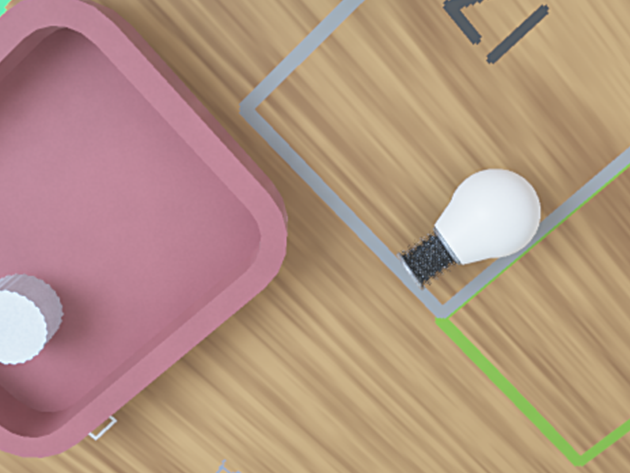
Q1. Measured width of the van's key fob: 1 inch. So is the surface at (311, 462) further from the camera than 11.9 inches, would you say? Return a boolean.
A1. false

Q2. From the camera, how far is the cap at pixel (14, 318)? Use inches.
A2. 6.5 inches

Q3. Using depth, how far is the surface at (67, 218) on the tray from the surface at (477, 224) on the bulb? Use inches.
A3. 4 inches

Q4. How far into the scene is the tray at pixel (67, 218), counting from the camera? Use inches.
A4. 6.7 inches

